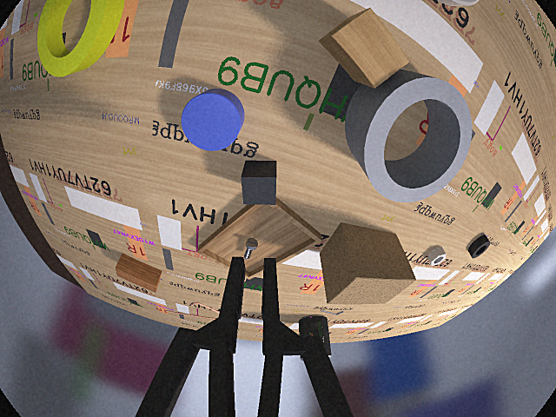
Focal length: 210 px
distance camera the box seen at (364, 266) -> roughly 194 mm
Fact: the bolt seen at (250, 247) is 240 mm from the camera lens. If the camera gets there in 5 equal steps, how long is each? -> 48 mm
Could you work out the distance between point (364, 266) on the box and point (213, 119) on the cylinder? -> roughly 194 mm
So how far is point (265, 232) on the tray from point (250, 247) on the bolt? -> roughly 25 mm
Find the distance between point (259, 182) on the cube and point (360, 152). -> roughly 83 mm
